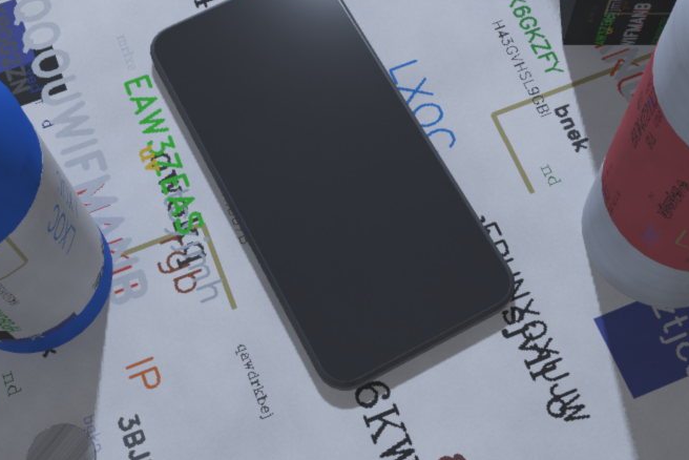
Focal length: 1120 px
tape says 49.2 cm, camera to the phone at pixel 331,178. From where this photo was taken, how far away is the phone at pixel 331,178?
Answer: From what you told me, 49.2 cm.
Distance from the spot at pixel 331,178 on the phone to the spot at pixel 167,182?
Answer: 7.5 cm
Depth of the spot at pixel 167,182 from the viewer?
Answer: That's 50.4 cm.
